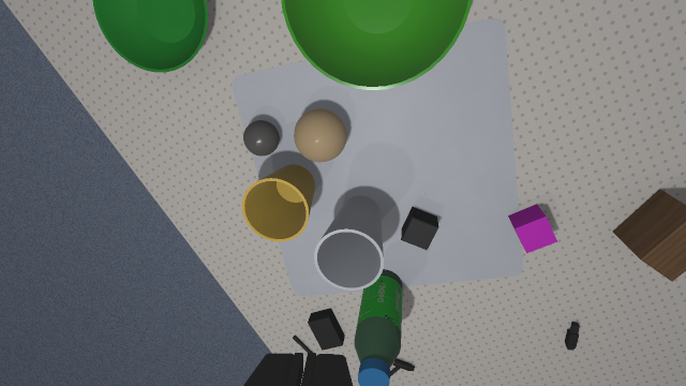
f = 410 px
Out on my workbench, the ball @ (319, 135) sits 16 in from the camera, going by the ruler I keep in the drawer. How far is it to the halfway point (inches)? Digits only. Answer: 8
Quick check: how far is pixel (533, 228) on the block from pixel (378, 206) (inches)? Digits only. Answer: 6.7
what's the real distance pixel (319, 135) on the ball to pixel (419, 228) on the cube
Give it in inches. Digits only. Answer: 6
